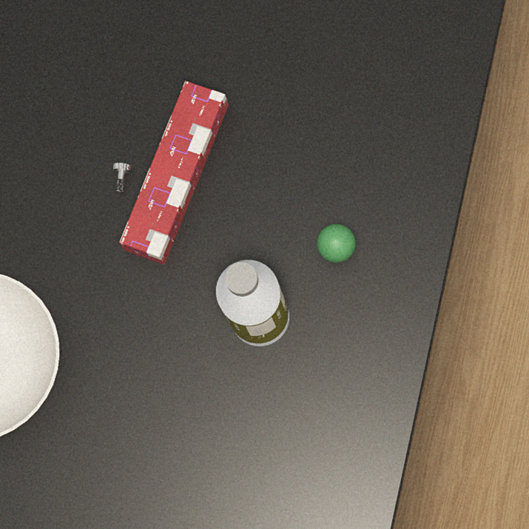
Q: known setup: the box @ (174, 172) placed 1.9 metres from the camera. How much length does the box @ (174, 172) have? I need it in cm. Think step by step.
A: Distance from the camera = 190.0 cm (given)
Endpoints: (140, 256), (208, 88)
Apparent span = √((208 - 140)² + (256 - 88)²) = 181 px
Focal length ≈ 1760 px
Actual span = distance from the camera · apparent span / focal length = 190.0 · 181 / 1760 = 19.5 cm
